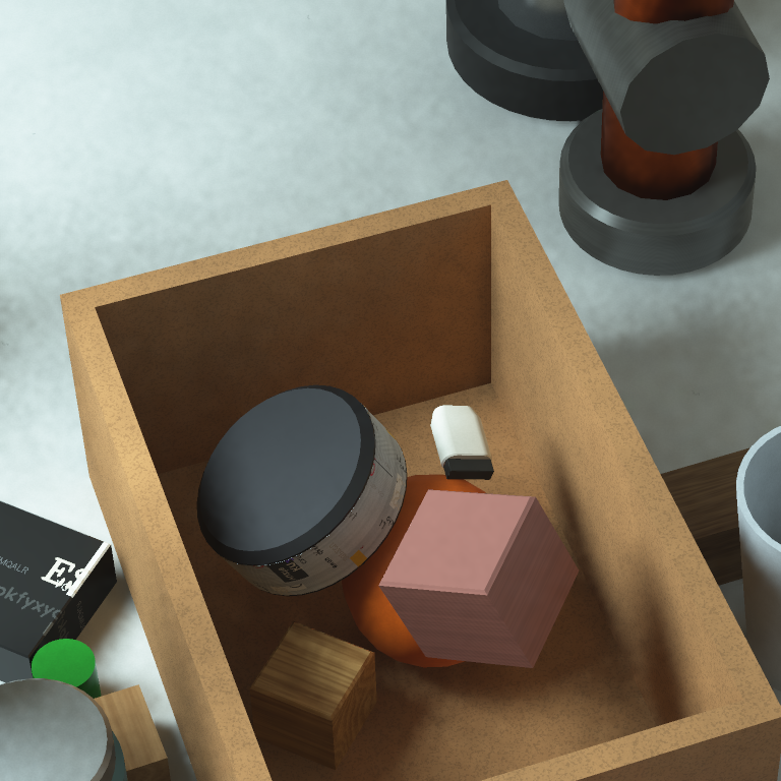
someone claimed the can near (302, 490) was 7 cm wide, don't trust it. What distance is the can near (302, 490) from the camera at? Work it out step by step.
Real size ≈ 8.4 cm
Edges: (228, 564), (374, 418)
Size in pixels = sqrt((374 - 228)^2 + (564 - 418)^2) = 206 px
Focal length ≈ 2940 px
Distance = focal length * real size / size in pixels = 2940 * 8.4 / 206 = 119.9 cm
